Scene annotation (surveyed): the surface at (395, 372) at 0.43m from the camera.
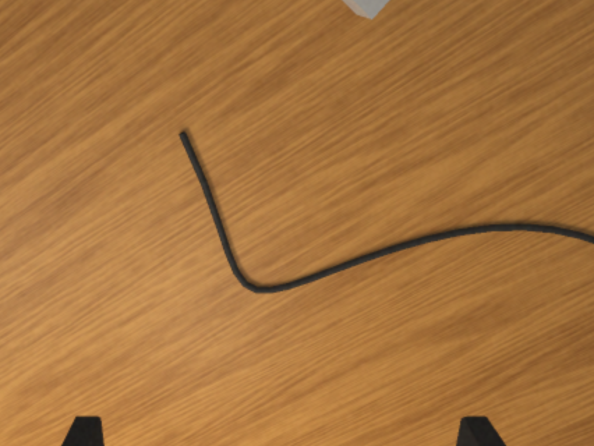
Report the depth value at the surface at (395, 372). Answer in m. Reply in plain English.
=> 0.43m, going by the figure you gave.
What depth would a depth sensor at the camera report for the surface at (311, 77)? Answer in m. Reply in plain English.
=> Depth: 0.35m.
